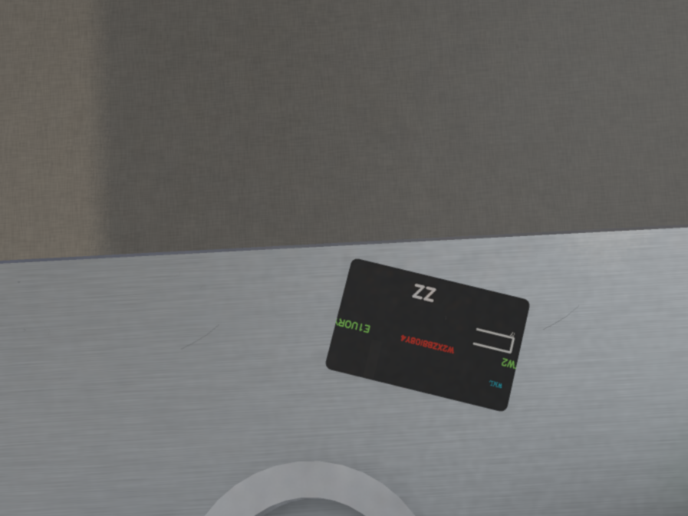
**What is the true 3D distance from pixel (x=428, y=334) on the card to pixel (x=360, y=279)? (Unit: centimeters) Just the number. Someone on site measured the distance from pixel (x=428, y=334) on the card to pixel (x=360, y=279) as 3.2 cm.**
3.2

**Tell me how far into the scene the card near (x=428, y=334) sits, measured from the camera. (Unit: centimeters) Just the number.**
40.3

